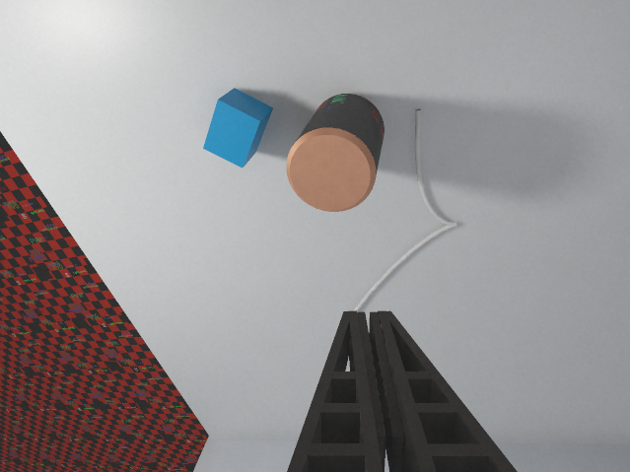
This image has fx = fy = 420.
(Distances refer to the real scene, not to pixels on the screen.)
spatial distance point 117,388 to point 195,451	54 centimetres.
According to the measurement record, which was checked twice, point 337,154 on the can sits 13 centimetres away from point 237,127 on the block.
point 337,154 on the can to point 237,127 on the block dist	13 centimetres.
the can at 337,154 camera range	33.6 centimetres.
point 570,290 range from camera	48.9 centimetres.
